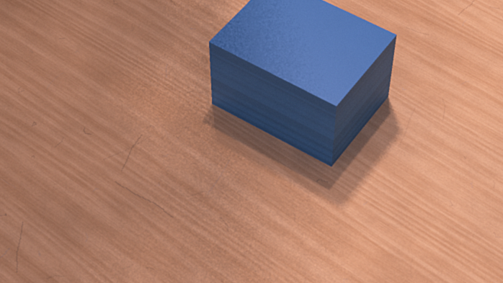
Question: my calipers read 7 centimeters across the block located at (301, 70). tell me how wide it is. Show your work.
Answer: Actual size ≈ 7.0 cm, as given
No estimate is needed, so the answer is 7.0 cm.
